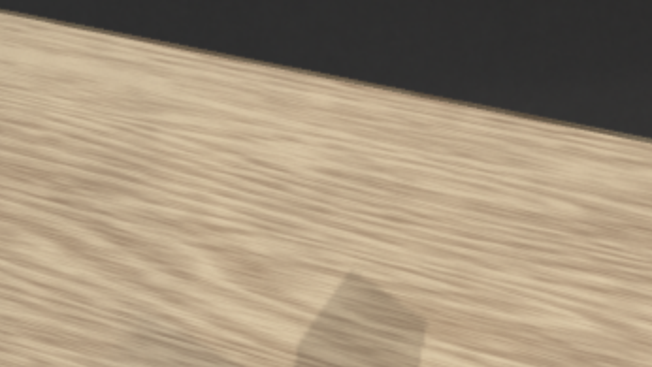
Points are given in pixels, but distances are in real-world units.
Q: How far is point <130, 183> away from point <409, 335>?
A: roughly 10.2cm
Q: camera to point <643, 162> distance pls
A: roughly 22.6cm
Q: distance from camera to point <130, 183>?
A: roughly 22.6cm
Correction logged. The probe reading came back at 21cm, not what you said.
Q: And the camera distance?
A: 21cm
